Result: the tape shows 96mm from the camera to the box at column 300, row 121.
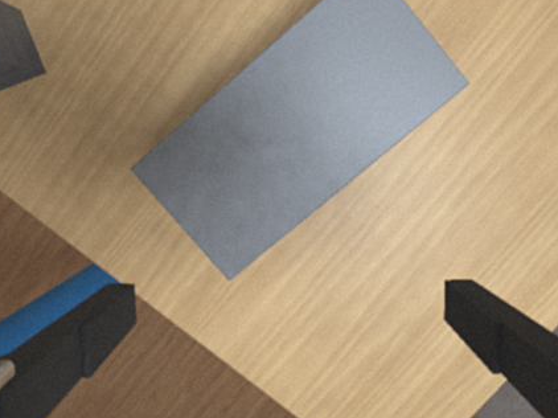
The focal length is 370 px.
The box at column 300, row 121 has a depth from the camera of 96mm.
